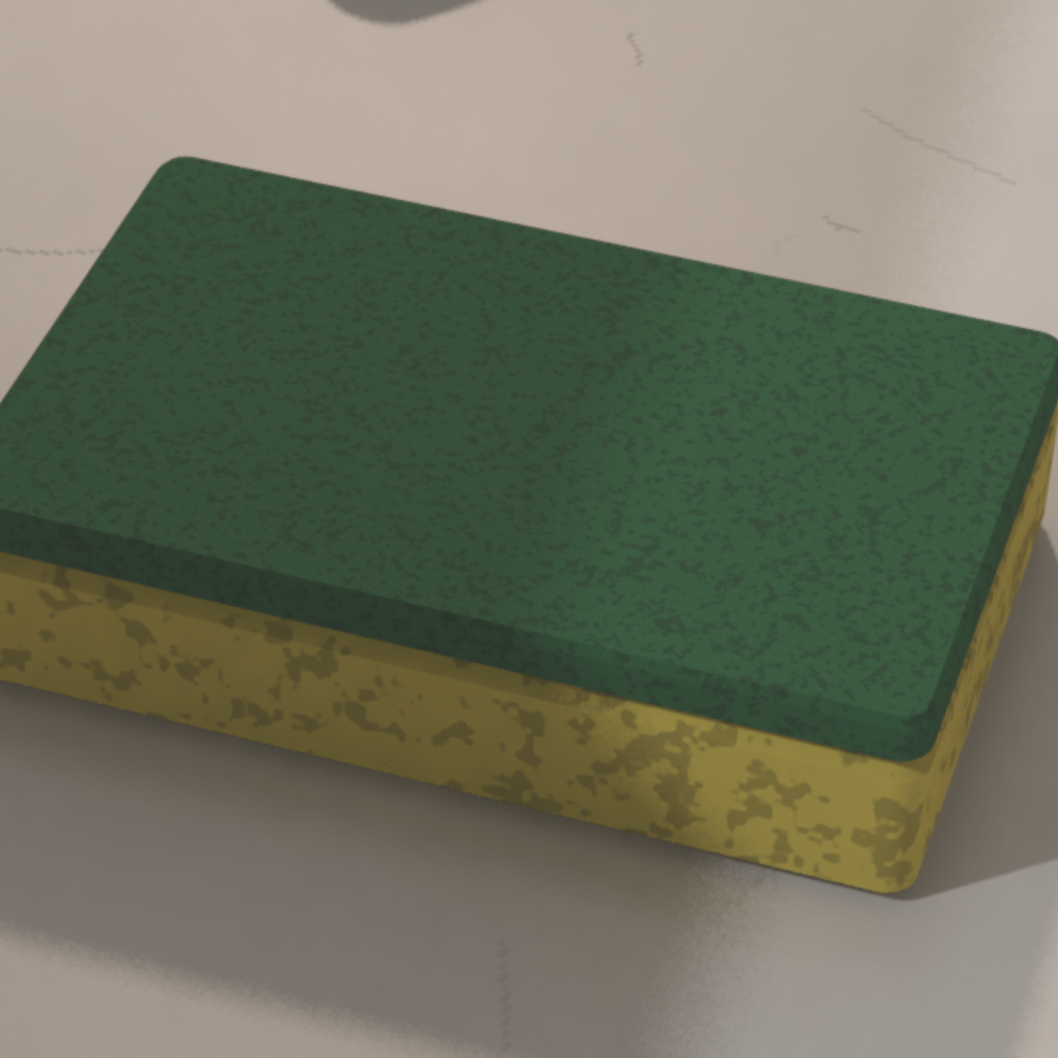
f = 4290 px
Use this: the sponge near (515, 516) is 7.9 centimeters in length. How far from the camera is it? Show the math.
Physical span = 7.9 cm (as stated)
Edges: (13, 382), (1006, 623)
Apparent span = √((1006 - 13)² + (623 - 382)²) = 1022 px
Depth = focal length × physical span / apparent span = 4290 × 7.9 / 1022 = 33.2 cm
